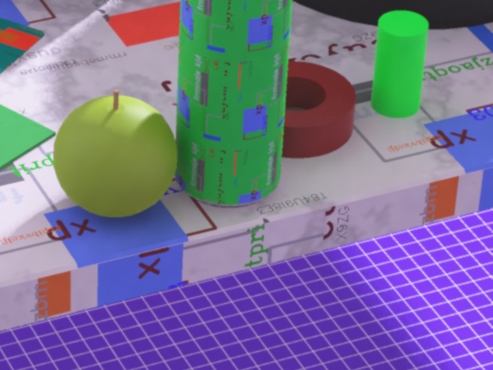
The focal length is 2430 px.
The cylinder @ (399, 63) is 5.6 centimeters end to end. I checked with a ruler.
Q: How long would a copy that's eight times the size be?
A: 44.8 centimeters
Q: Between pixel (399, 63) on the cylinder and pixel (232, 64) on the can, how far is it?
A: 13.6 centimeters
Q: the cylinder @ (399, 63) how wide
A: 2.5 centimeters
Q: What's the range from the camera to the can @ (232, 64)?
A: 115.2 centimeters
